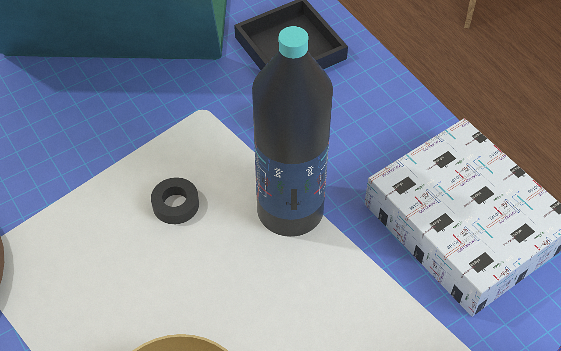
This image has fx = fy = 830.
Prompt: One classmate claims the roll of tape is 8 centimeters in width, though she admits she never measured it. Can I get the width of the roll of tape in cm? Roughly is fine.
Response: 6

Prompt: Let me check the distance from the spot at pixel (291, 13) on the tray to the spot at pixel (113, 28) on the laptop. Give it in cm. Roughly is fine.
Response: 29

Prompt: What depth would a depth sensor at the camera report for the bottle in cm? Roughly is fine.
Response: 89

